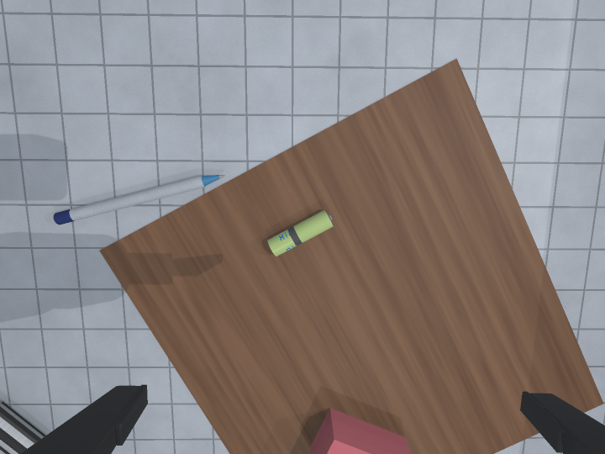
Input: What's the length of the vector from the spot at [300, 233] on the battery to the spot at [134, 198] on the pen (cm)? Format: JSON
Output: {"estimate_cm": 12.5}
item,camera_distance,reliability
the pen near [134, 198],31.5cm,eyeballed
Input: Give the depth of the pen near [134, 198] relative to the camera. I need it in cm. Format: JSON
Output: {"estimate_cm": 30.5}
